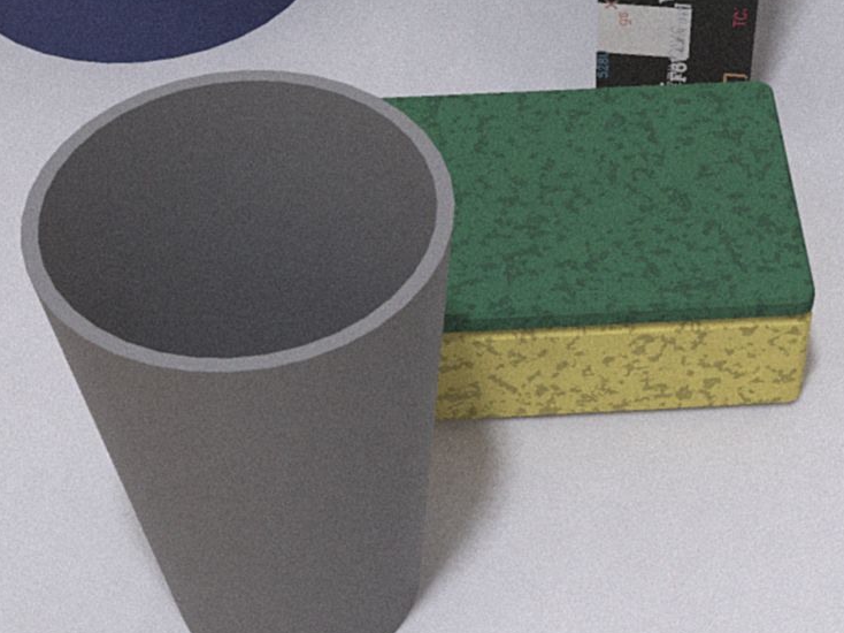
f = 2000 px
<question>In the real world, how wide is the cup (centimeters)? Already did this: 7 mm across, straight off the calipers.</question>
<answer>I think there's been a mix-up: it looks like 7 cm, not 7 mm.</answer>
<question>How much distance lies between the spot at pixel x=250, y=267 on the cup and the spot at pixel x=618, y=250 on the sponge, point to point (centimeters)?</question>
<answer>About 8.9 cm</answer>
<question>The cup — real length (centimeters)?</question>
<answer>About 12.1 cm</answer>
